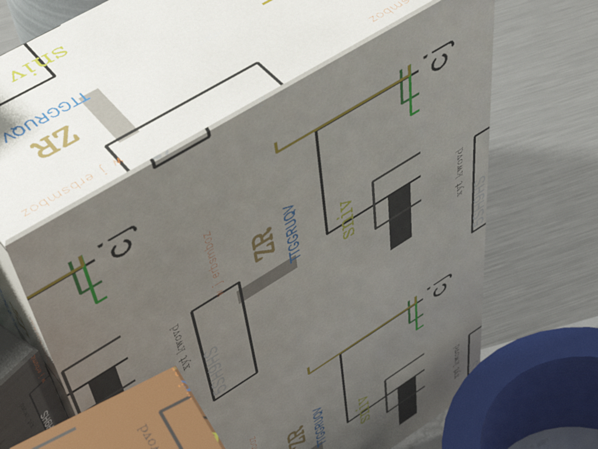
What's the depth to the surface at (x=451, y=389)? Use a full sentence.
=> The surface at (x=451, y=389) sits 481 millimetres from the camera.
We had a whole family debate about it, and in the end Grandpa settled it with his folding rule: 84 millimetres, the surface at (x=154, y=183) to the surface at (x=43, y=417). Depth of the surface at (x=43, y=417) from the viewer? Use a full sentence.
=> The distance from the camera to the surface at (x=43, y=417) is 365 millimetres.
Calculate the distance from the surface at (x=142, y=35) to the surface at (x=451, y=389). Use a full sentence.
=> The Euclidean distance from the surface at (x=142, y=35) to the surface at (x=451, y=389) measures 231 millimetres.
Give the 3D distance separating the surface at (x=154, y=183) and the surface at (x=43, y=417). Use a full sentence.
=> The straight-line distance between the surface at (x=154, y=183) and the surface at (x=43, y=417) is 84 millimetres.
